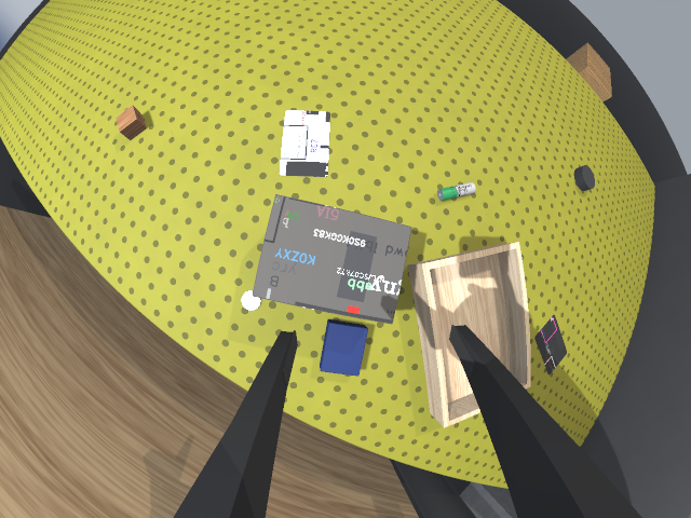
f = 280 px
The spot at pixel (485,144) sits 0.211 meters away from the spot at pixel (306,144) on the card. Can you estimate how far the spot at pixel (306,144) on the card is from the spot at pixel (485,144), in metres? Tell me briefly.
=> Straight line: 0.211 meters.
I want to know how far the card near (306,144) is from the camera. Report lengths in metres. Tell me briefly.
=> The camera is 0.259 meters from the card near (306,144).
